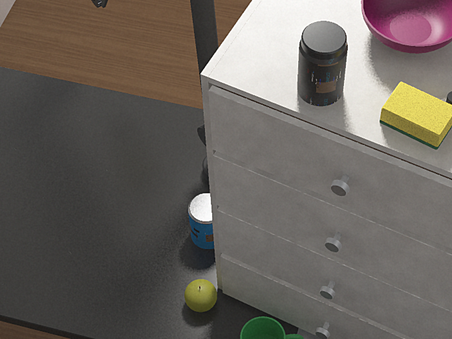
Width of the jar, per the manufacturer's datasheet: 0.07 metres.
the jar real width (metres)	0.07
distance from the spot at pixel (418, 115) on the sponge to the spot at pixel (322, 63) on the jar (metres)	0.16
